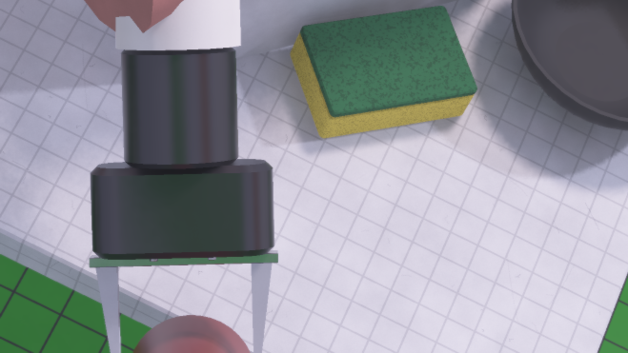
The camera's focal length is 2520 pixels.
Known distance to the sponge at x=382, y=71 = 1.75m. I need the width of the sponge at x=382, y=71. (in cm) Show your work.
Depth ≈ 175.0 cm (from the question)
Endpoints: (374, 15), (392, 126)
Size in the image = √((392 − 374)² + (126 − 15)²) = 112 px
Real size = depth × size in the image / focal length = 175.0 × 112 / 2520 = 7.8 cm
